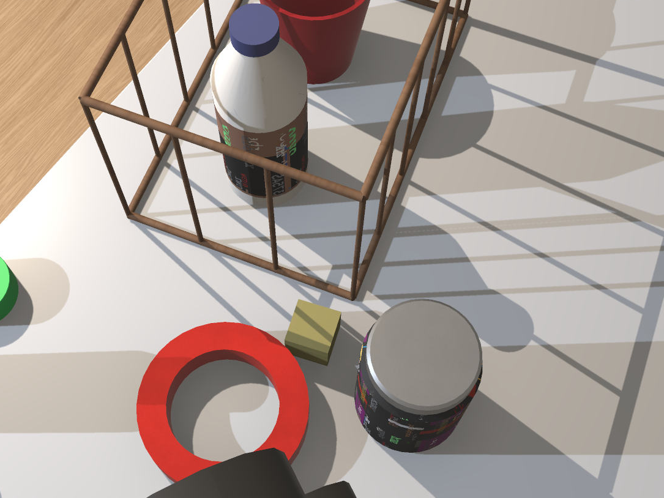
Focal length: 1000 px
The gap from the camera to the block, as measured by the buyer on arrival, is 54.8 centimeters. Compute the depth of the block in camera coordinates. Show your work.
Distance = 54.8 cm (from the question)
Answer: 54.8 cm
